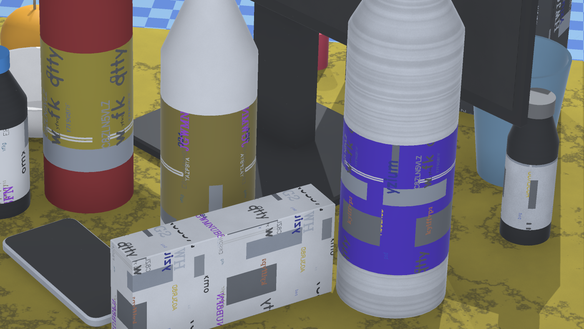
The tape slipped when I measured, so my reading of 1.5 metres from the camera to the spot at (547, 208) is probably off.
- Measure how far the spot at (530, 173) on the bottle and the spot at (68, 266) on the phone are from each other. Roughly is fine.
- about 0.4 metres
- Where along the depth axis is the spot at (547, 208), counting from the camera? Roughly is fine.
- about 1.9 metres
